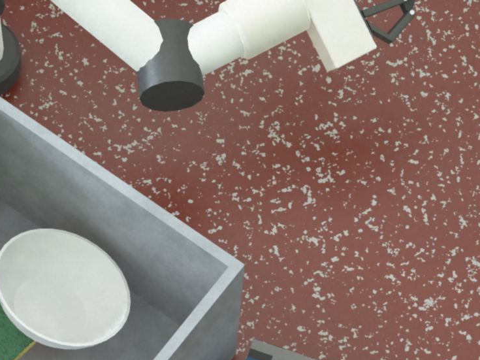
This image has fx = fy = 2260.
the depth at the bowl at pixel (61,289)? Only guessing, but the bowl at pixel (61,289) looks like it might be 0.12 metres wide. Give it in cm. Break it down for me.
Physical span ≈ 13.3 cm
Edge pixels: (10, 239), (109, 337)
Apparent span = √((109 − 10)² + (337 − 239)²) = 139 px
Depth = focal length × physical span ÷ apparent span = 2260 × 13.3 ÷ 139 = 216.2 cm
